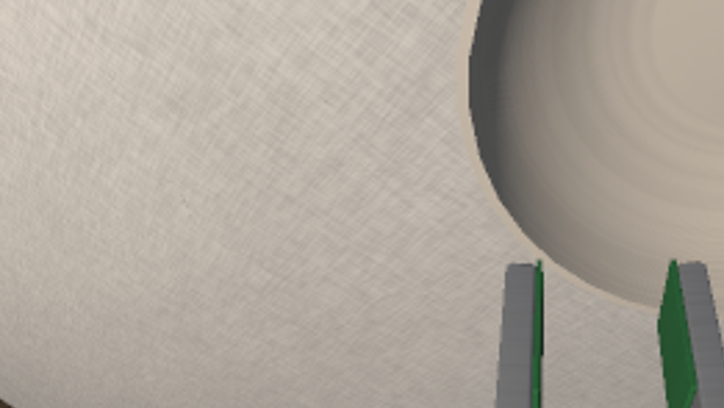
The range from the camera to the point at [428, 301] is 274 millimetres.
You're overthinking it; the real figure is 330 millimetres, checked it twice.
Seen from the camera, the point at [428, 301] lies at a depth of 330 millimetres.
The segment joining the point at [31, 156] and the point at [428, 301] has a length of 244 millimetres.
